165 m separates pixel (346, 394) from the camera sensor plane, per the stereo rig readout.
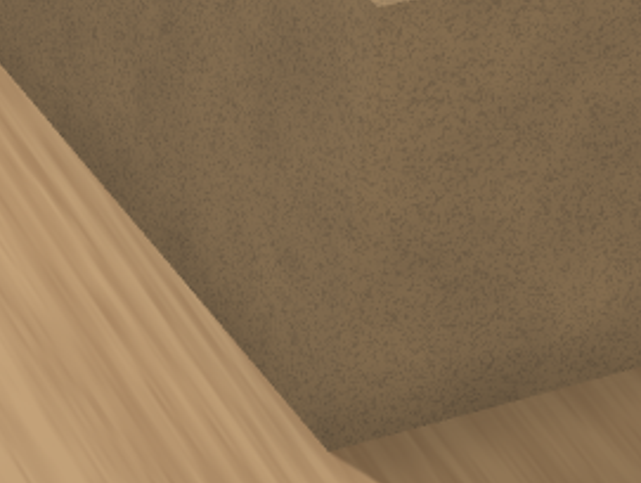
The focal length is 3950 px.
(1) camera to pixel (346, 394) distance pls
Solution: About 165cm, going by the photo. Is 165 m a typo?
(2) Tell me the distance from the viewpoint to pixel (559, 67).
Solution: Around 161cm.
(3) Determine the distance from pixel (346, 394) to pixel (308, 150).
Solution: Around 11cm.
